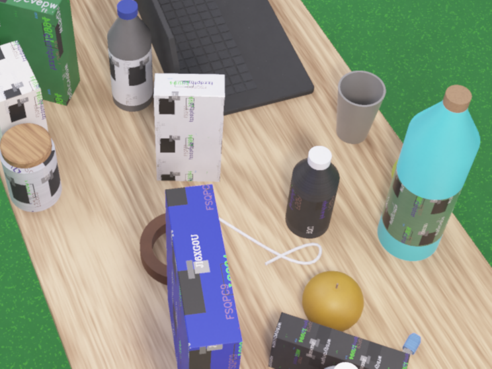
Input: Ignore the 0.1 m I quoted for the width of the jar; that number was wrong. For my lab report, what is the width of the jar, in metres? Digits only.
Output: 0.08
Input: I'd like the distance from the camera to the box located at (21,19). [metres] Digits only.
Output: 1.37
